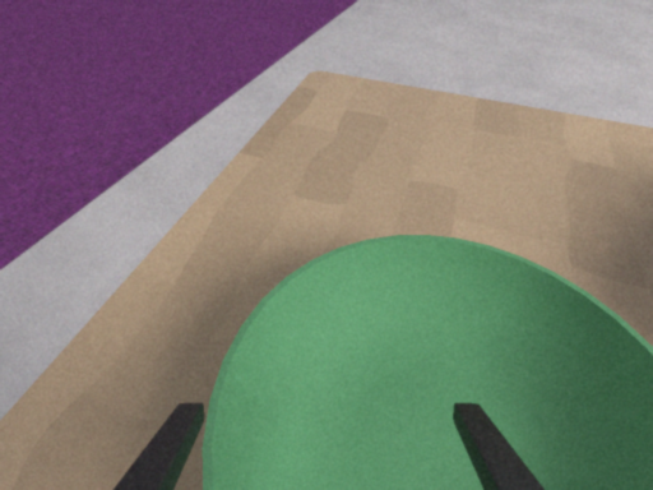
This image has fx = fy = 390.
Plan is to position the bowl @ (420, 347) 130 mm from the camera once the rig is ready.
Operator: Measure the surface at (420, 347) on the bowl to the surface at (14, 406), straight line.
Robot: Between the surface at (420, 347) on the bowl and the surface at (14, 406), the distance is 190 mm.
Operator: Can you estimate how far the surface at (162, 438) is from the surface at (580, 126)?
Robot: A straight line from the surface at (580, 126) to the surface at (162, 438) would be 417 mm long.
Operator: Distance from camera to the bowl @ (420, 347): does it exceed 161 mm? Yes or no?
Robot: yes
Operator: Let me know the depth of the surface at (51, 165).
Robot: Relative to the camera, the surface at (51, 165) sits at a depth of 1730 mm.
